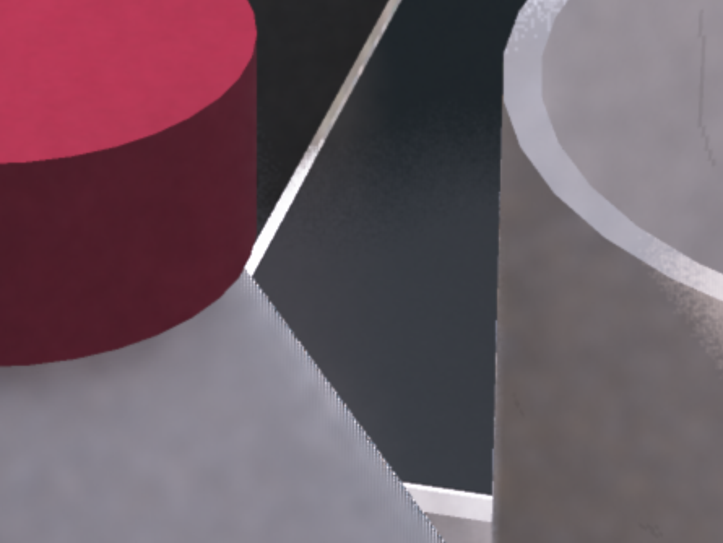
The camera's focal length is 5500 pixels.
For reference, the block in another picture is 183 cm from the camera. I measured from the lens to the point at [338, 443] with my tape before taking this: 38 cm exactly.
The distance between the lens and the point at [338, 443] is 38 cm.
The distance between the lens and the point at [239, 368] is 37 cm.
